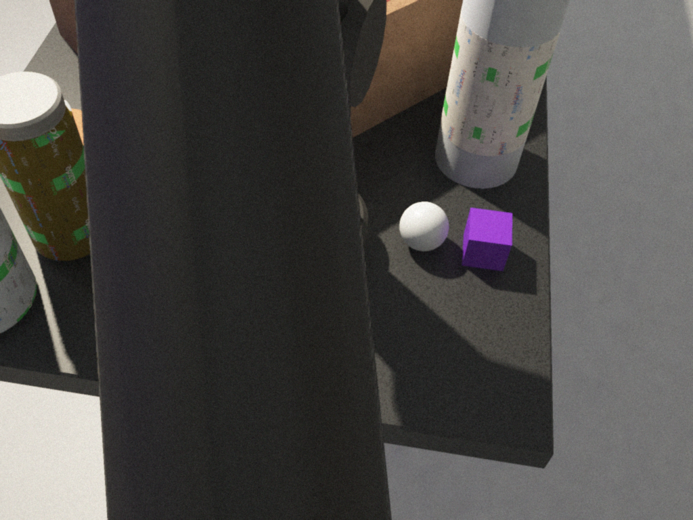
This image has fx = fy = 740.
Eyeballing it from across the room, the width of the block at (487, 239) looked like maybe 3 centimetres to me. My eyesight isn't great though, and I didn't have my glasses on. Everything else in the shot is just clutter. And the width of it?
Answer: 3.7 centimetres.
